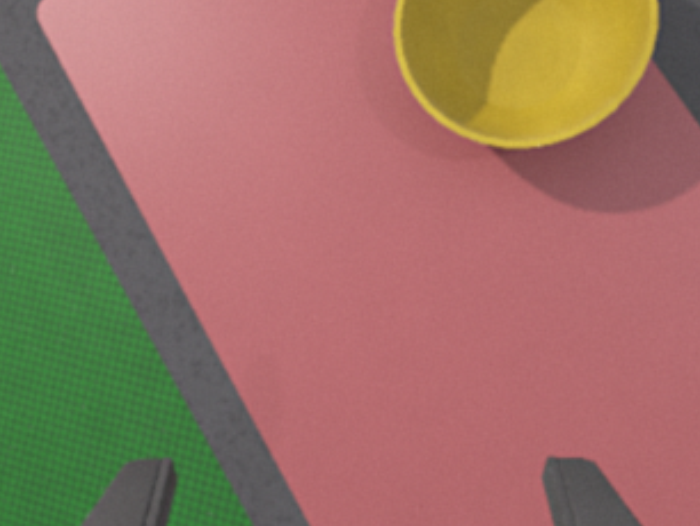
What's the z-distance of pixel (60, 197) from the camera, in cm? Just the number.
125.3

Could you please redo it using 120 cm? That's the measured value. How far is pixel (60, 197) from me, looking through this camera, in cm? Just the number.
120

